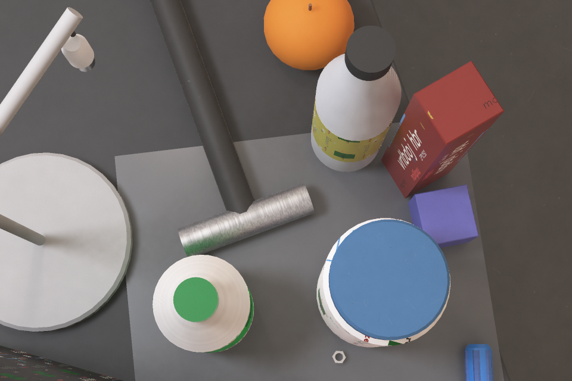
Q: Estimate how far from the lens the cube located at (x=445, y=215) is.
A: 734 millimeters
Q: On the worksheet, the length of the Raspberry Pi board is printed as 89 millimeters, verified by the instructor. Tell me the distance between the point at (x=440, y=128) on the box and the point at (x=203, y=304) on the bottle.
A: 196 millimeters
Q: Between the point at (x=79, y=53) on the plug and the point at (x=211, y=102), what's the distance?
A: 242 millimeters
